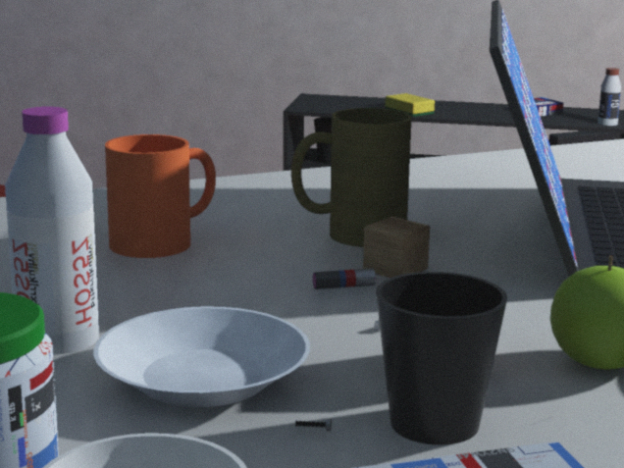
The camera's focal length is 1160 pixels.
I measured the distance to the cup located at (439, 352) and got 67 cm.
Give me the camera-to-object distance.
67 cm
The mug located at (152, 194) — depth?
100 cm
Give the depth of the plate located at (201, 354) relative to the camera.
81.1 cm
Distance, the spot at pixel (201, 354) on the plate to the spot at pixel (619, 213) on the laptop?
50 cm
